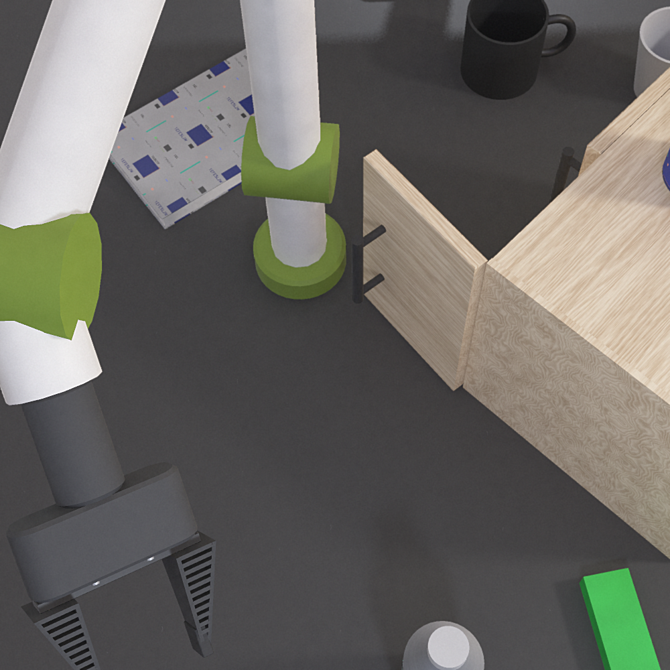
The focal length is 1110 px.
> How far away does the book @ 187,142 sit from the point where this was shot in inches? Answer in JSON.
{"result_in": 48.2}
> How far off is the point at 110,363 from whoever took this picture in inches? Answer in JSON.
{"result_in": 44.3}
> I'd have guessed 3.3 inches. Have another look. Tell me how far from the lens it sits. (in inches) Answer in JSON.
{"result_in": 44.3}
